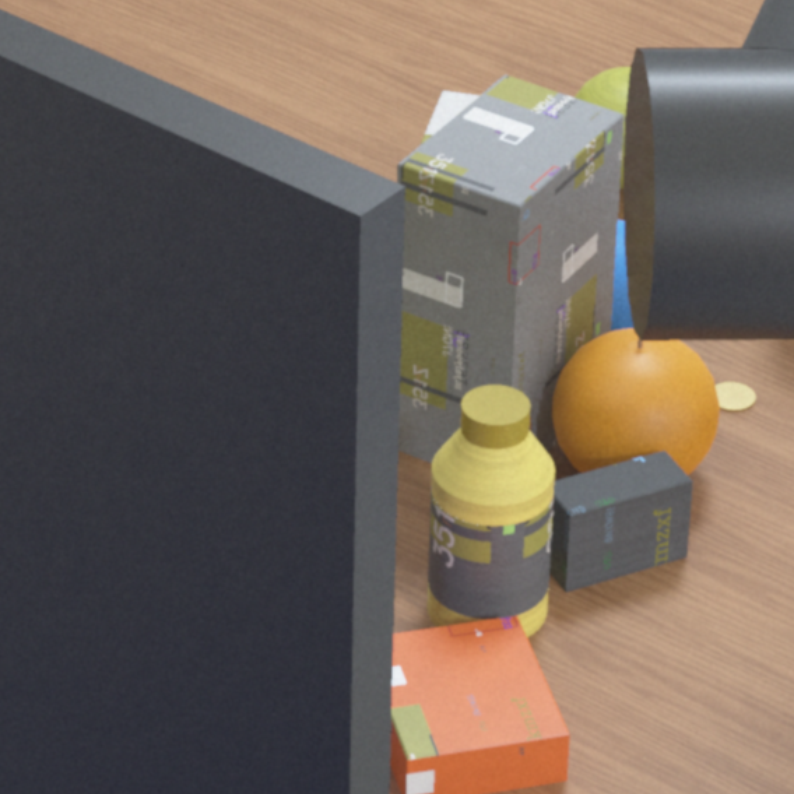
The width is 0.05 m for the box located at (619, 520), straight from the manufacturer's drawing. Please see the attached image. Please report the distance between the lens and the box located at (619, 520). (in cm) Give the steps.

Physical span = 5.0 cm (as stated)
Edges: (551, 539), (691, 500)
Span in pixels = sqrt((691 - 551)**2 + (539 - 500)**2) = 145 px
Focal length ~ 3960 px
Distance = focal length * physical span / span in pixels = 3960 * 5.0 / 145 = 136.6 cm
